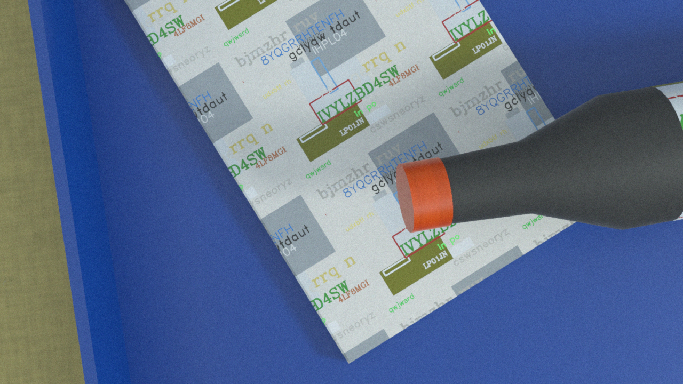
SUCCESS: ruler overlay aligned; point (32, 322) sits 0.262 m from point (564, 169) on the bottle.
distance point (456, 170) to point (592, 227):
0.103 m
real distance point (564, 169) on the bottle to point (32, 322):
0.262 m
